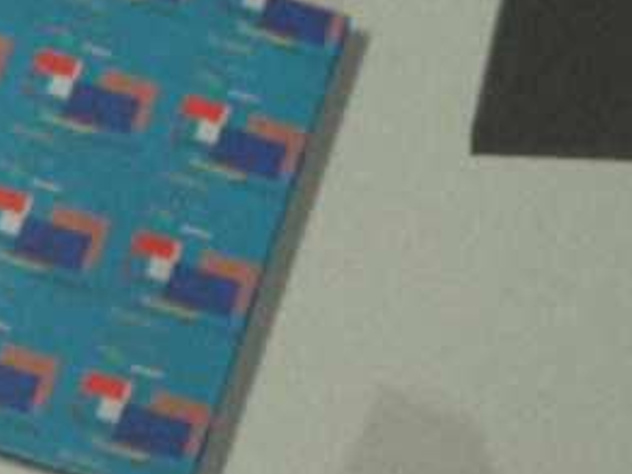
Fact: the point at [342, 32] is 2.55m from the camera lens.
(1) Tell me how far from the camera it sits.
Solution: That's given as 2.55m.
